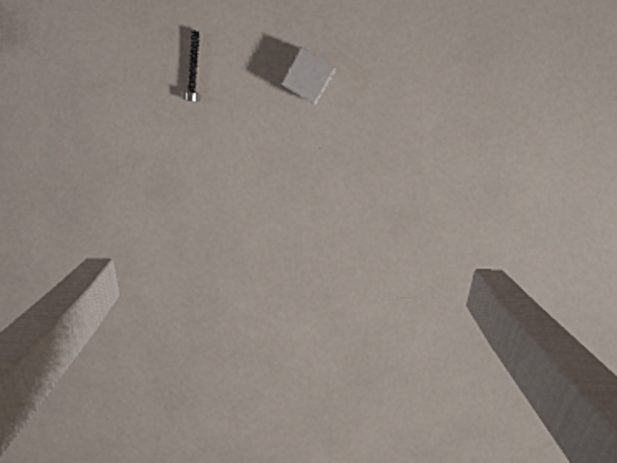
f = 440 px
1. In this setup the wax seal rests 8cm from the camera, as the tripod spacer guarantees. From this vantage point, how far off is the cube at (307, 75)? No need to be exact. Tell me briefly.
32cm or so.
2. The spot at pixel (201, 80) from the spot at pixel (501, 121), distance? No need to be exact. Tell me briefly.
Roughly 23cm in a straight line.
